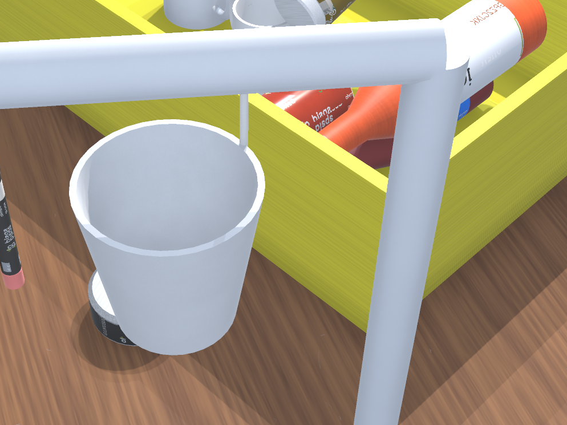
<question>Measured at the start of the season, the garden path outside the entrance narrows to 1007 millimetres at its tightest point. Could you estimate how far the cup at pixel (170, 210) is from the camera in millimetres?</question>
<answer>493 millimeters.</answer>
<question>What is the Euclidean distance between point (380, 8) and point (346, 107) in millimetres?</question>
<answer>242 millimeters.</answer>
